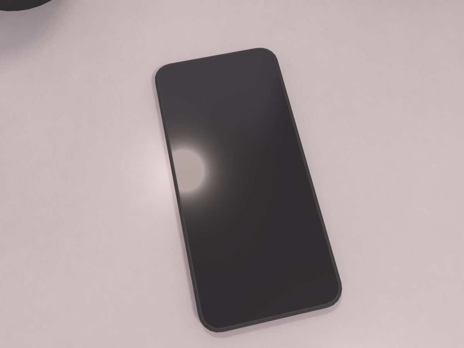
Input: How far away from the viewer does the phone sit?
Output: The phone sits 216 millimetres from the camera.
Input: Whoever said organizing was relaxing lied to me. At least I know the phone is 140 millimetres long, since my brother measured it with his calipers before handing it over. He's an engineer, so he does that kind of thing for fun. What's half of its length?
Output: That would be 70 millimetres.
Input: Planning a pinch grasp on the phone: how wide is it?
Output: The span of the phone from edge to edge is 68 millimetres.
